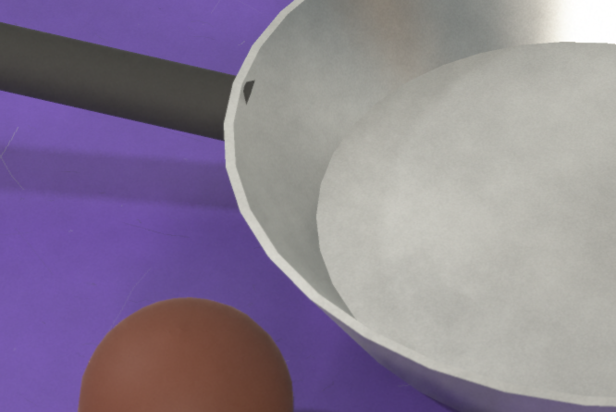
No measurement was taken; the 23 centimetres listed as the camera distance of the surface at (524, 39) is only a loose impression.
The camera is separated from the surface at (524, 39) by 56.7 centimetres.
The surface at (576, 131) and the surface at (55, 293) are 18.8 centimetres apart.
